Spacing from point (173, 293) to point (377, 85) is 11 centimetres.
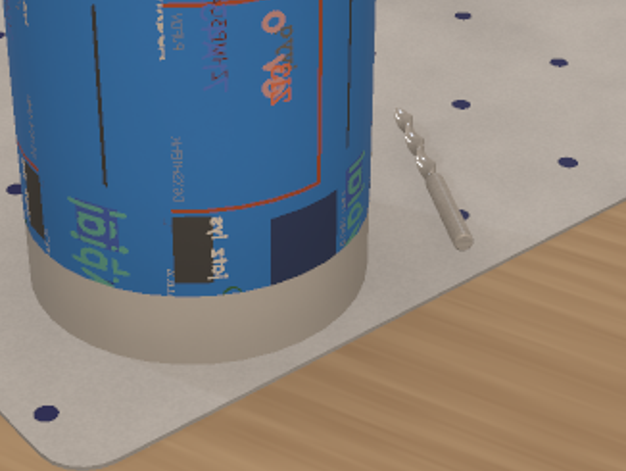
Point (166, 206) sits 25.9 centimetres from the camera.
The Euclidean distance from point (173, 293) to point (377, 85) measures 11 centimetres.
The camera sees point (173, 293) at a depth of 26.9 centimetres.
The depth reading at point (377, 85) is 36.2 centimetres.
